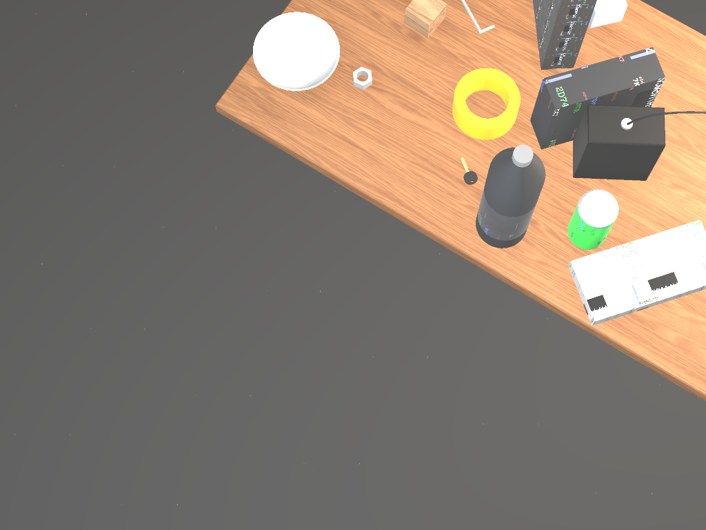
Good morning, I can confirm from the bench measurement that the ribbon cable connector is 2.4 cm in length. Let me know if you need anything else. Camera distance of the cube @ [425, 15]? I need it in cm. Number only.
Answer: 245
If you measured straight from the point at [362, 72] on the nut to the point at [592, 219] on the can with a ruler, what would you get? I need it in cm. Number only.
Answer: 50
